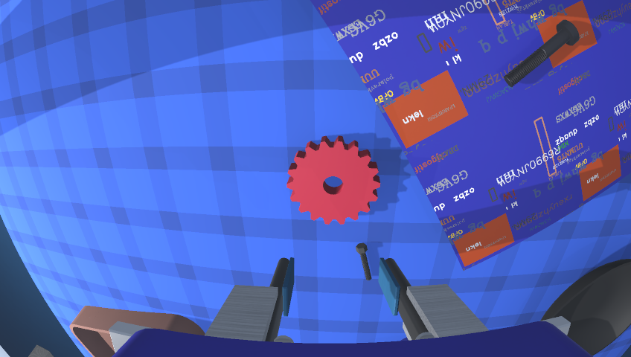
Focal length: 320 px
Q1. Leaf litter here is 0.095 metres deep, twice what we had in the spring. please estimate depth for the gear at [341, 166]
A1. 0.172 metres

